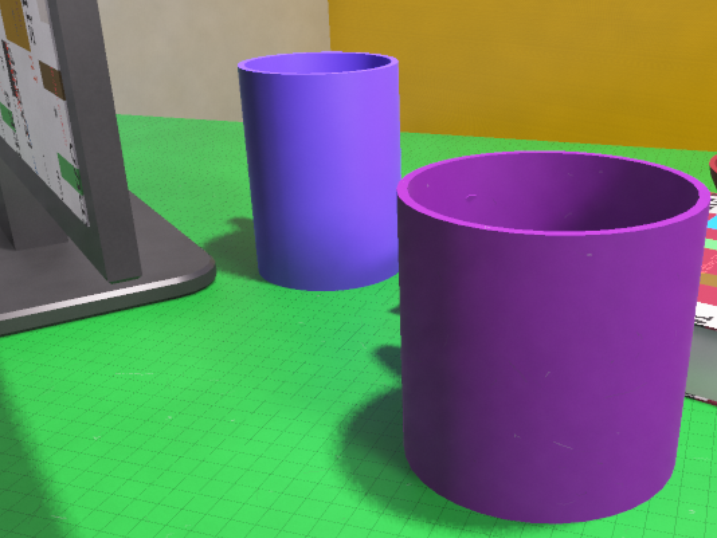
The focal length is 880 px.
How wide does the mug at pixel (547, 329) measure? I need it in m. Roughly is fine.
0.08
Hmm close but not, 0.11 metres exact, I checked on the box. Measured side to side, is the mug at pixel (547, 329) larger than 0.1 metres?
Yes
